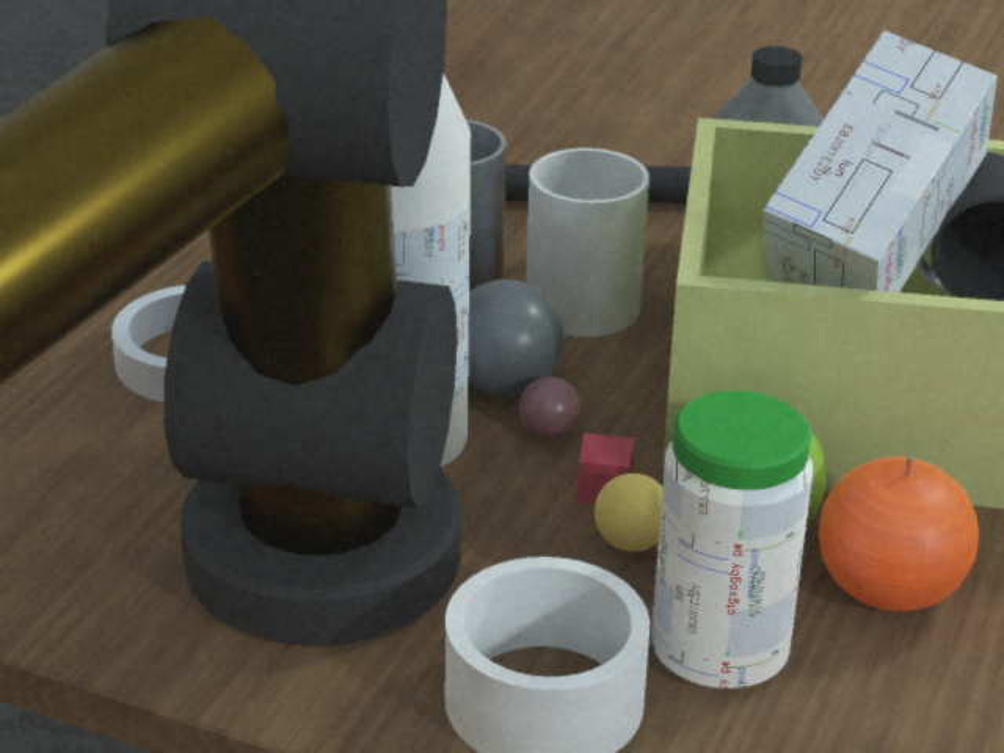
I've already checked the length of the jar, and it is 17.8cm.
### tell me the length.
17.8cm

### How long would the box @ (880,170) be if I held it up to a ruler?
About 17.8cm

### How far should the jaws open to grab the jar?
About 8.2cm

